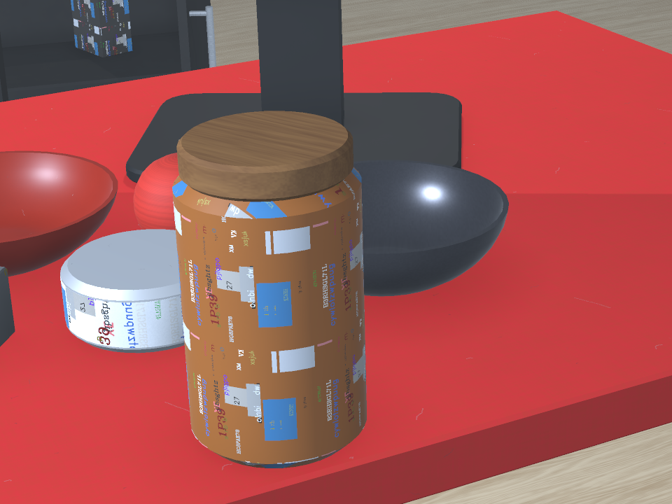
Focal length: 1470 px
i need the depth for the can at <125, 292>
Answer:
72.3 cm
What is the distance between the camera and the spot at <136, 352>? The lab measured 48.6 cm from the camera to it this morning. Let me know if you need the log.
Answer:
48.6 cm
